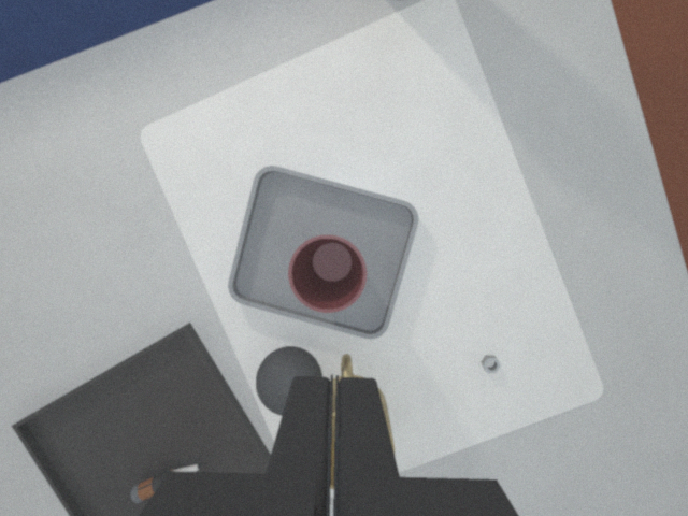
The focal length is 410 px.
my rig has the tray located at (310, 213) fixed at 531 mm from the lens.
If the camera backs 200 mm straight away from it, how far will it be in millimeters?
731 mm
